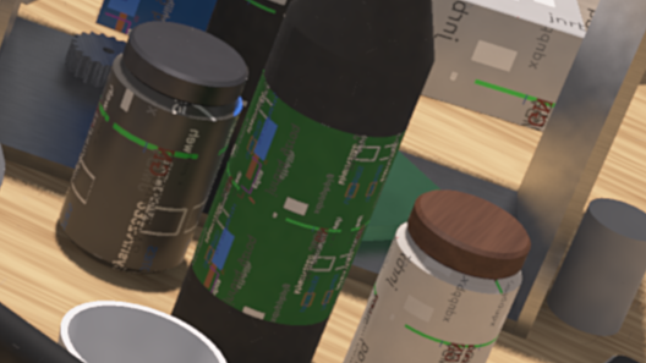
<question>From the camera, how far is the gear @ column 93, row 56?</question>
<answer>About 5.7 feet</answer>
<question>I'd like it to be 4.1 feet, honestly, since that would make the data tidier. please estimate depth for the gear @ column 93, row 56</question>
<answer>About 5.7 feet</answer>
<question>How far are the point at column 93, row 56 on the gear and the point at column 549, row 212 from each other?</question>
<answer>About 0.9 feet</answer>
